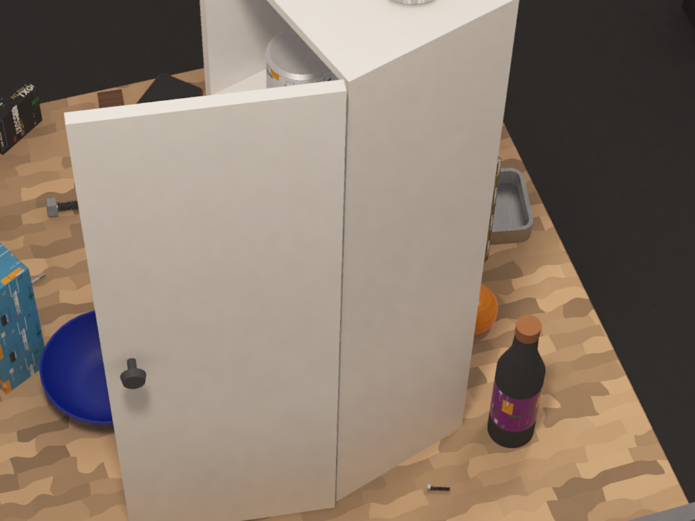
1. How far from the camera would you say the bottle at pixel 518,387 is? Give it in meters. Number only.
2.17
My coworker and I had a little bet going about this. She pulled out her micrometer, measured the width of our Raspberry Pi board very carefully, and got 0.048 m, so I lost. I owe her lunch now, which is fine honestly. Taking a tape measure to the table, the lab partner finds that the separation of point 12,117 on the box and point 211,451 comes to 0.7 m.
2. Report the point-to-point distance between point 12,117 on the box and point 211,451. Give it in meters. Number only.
0.7
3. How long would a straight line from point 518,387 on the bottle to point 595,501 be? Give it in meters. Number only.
0.19
